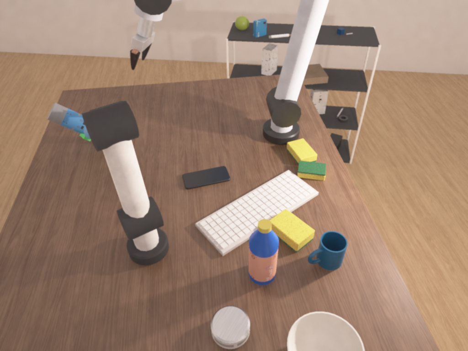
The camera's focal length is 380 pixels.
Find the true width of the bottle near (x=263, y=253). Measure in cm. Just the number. 6.4
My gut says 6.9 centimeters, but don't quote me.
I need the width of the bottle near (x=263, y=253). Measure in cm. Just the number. 6.4
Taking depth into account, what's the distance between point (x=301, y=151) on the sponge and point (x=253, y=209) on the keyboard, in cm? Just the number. 29.3
